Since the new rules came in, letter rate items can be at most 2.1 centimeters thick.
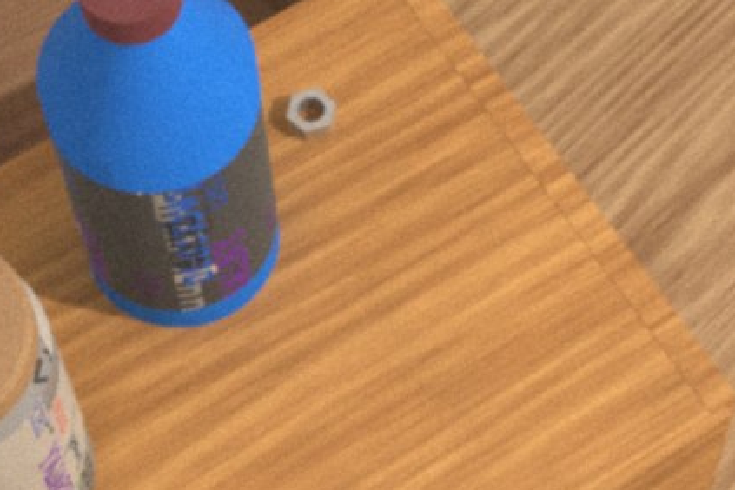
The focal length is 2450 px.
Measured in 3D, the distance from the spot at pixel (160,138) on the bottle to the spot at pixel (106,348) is 13.8 centimeters.
